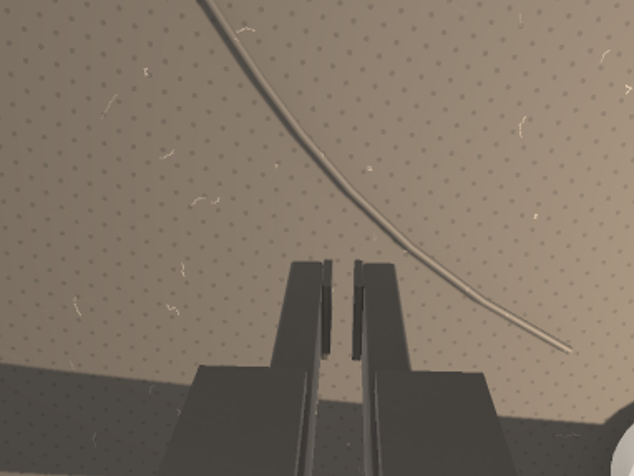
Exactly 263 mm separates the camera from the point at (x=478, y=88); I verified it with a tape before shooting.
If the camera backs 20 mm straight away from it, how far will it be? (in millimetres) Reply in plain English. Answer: That comes to 283 mm.
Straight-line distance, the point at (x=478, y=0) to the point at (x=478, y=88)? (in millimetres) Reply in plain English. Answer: Straight line: 36 mm.
